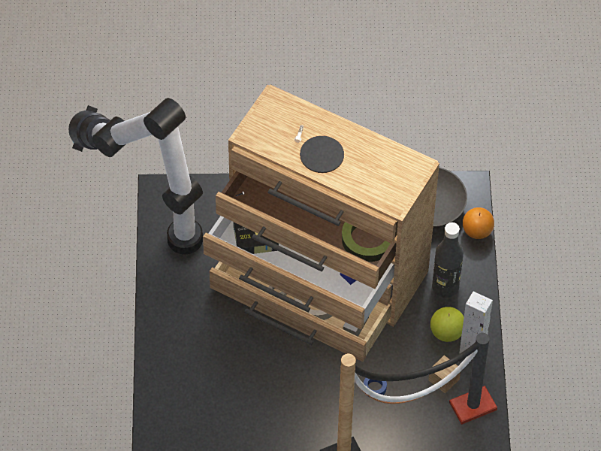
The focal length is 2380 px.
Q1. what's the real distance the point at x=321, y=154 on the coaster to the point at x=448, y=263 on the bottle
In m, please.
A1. Just about 0.4 m.

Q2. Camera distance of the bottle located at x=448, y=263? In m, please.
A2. I'd estimate 5.09 m.

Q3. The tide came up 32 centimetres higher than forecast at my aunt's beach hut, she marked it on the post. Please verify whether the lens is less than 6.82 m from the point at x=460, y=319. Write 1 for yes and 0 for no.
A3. 1

